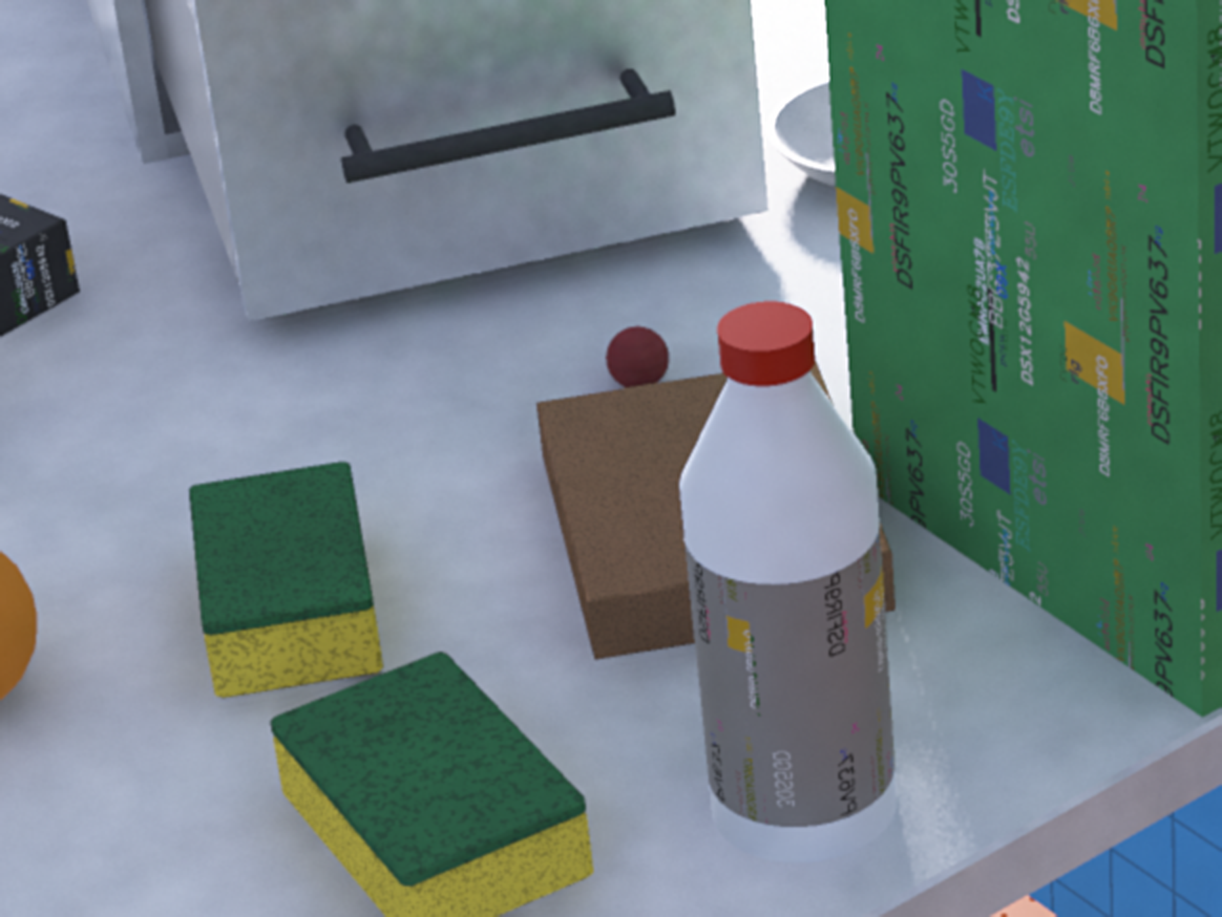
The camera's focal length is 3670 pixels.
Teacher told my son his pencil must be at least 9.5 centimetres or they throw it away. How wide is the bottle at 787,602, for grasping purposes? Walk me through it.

Depth ≈ 117.5 cm
Edges: (690, 590), (880, 574)
Span in pixels = √((880 − 690)² + (590 − 574)²) = 191 px
Actual span = depth × span in pixels ÷ focal length = 117.5 × 191 ÷ 3670 = 6.1 cm
